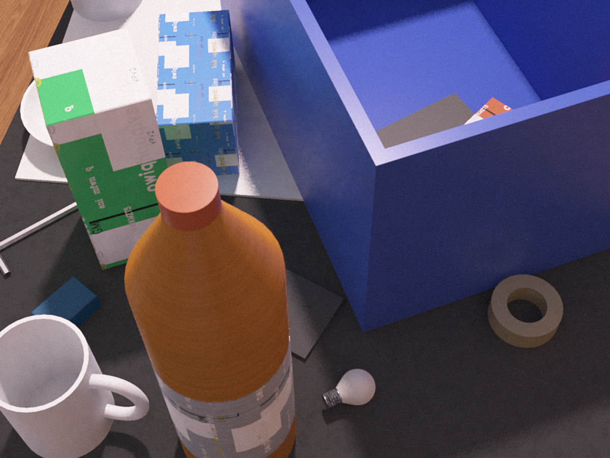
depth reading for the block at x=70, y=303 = 28.8 in
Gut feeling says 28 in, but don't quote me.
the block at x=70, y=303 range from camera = 28.8 in
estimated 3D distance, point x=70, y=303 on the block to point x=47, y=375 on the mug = 2.4 in
